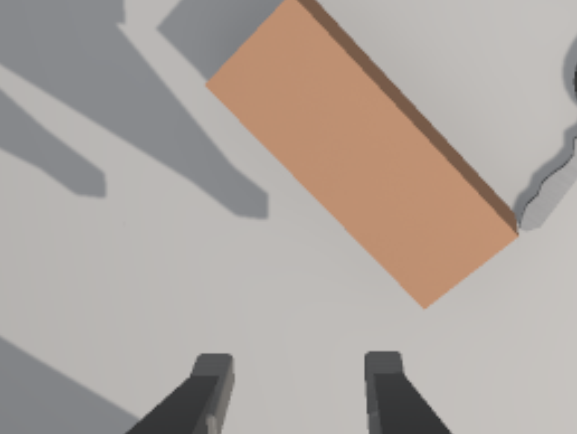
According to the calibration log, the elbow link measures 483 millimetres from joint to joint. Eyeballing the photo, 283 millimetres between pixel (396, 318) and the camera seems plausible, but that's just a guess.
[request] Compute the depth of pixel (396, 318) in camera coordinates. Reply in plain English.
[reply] Maybe 204 millimetres.
